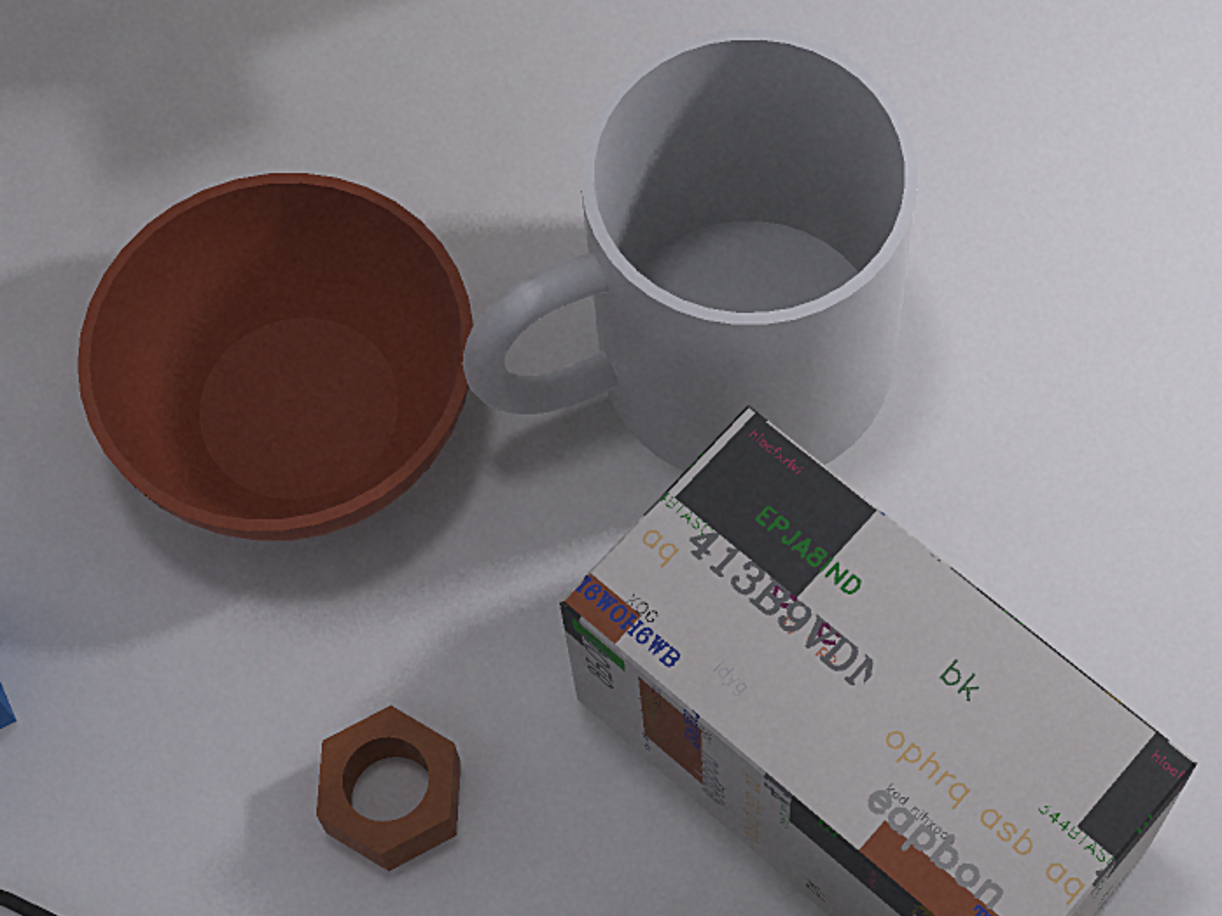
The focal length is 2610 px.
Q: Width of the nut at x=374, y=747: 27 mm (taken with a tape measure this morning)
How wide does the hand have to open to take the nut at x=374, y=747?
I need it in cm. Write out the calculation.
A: Physical size: about 2.7 cm (as stated)
No estimate is needed, so the answer is 2.7 cm.
